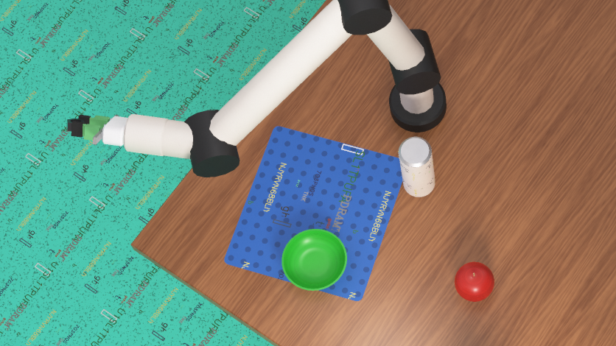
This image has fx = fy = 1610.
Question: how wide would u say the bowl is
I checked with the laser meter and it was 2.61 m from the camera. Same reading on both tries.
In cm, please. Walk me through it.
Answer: Distance from the camera ~ 261.0 cm (as stated)
Edge pixels: (281, 259), (346, 259)
Size in pixels = 346 - 281 = 65 px
True size = distance from the camera * size in pixels / focal length = 261.0 * 65 / 1610 = 10.5 cm
